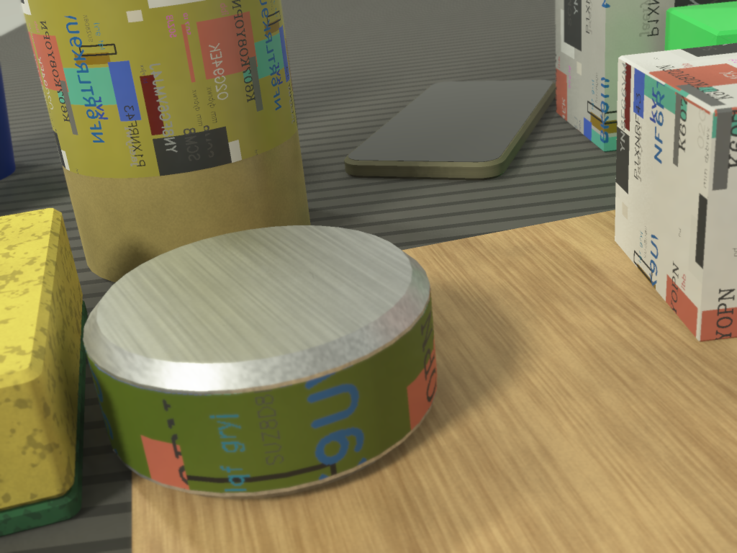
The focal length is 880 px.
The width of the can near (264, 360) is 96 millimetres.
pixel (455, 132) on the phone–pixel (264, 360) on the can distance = 318 millimetres.
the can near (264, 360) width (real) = 96 millimetres.
